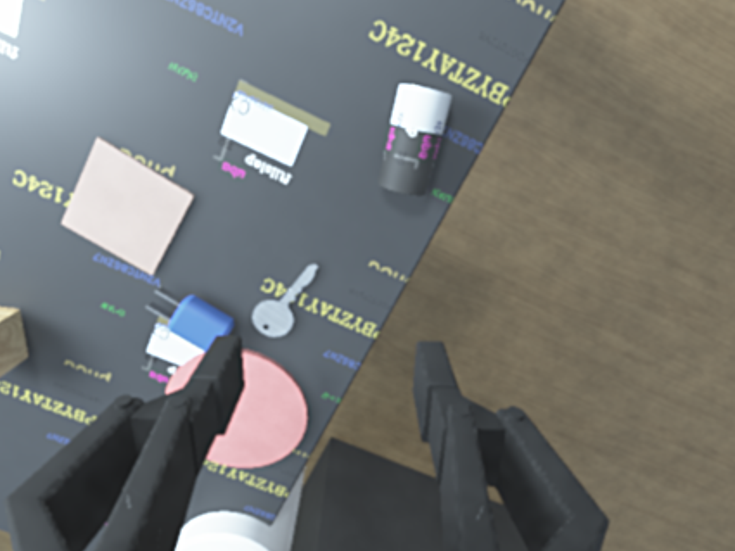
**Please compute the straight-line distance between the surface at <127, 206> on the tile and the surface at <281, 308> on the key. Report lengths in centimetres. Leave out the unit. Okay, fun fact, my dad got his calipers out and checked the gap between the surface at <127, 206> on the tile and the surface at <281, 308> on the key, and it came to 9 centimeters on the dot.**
9

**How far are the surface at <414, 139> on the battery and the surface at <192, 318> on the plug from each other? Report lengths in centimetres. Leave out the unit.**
14

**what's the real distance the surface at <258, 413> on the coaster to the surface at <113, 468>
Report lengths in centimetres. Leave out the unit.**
16

